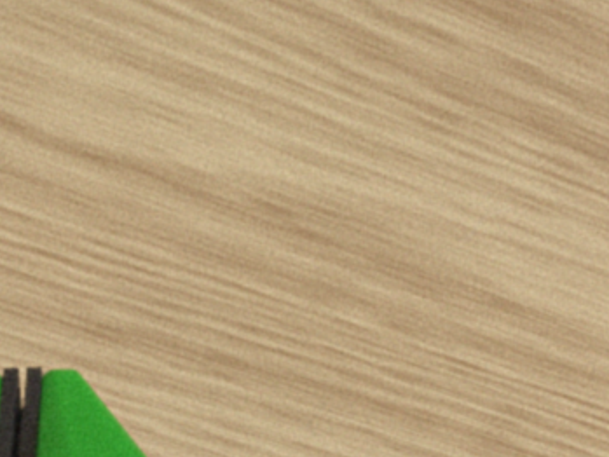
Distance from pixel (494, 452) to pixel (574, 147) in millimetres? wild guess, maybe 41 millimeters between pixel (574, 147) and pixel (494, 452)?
about 54 millimeters

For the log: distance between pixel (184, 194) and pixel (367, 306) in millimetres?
about 32 millimeters

